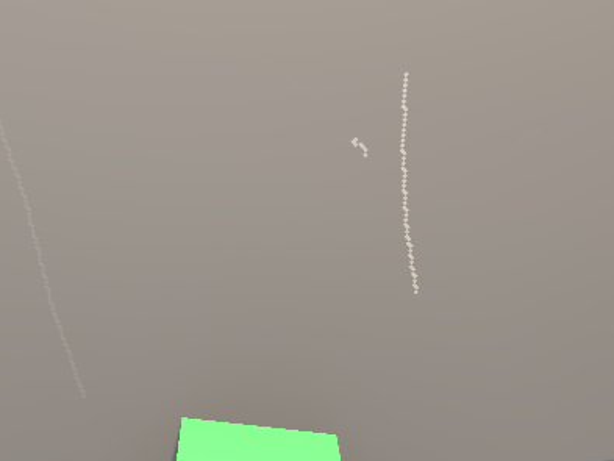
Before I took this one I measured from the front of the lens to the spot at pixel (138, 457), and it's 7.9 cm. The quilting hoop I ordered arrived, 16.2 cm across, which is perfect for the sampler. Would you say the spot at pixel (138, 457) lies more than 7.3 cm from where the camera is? Yep
